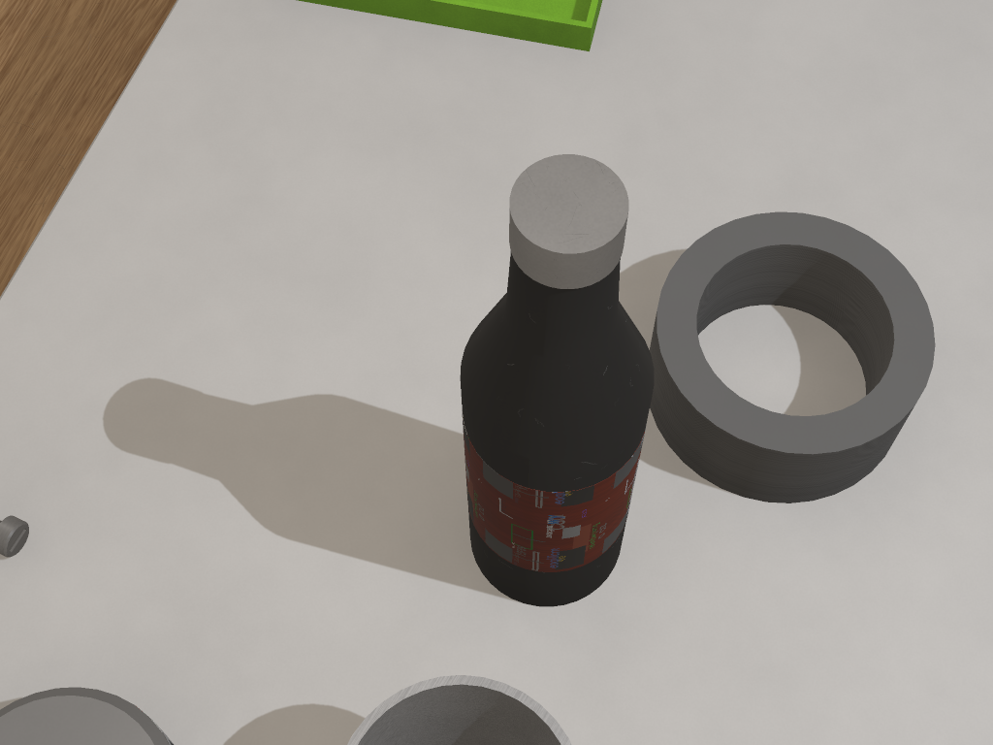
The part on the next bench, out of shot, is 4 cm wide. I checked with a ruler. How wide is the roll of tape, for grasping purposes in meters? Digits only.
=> 0.105
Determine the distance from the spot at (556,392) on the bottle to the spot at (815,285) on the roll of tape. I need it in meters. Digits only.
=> 0.219
